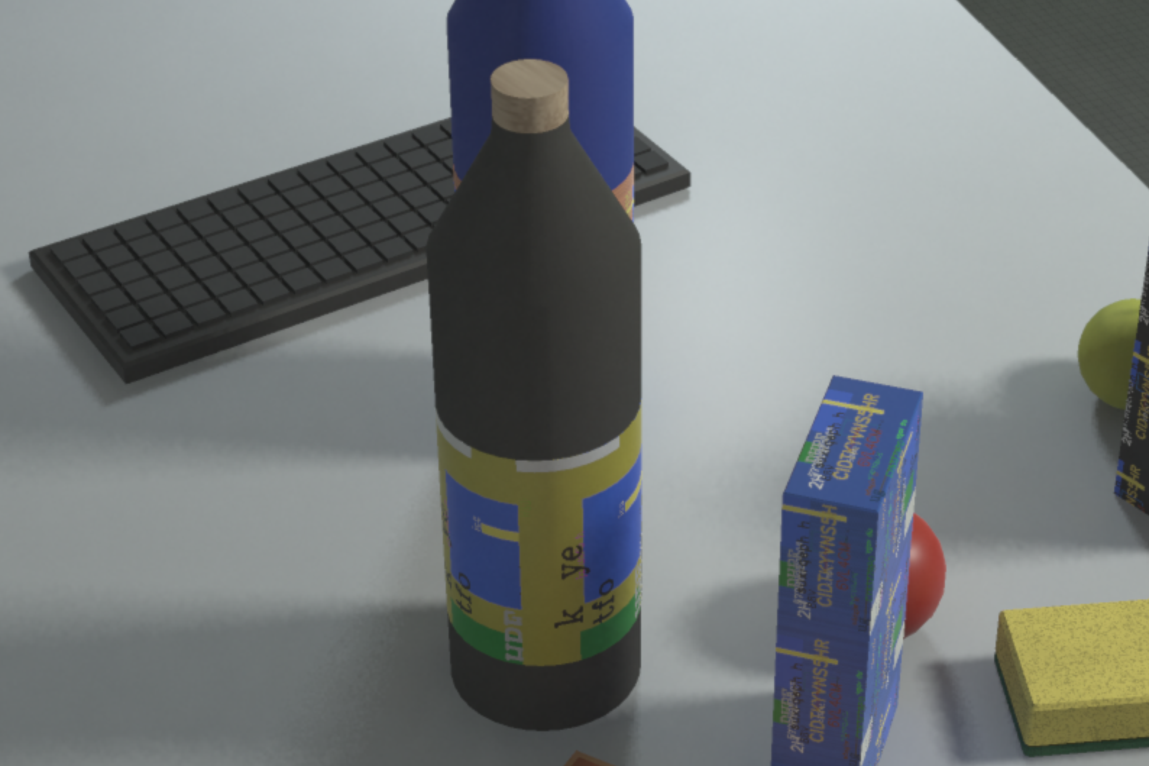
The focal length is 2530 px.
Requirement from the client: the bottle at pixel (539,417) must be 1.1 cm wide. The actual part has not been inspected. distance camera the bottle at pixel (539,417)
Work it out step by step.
Physical span ≈ 8.5 cm
Opposite edges: (436, 400), (640, 390)
Span in pixels = √((640 − 436)² + (400 − 390)²) = 204 px
Distance from the camera = focal length × physical span ÷ span in pixels = 2530 × 8.5 ÷ 204 = 105.4 cm
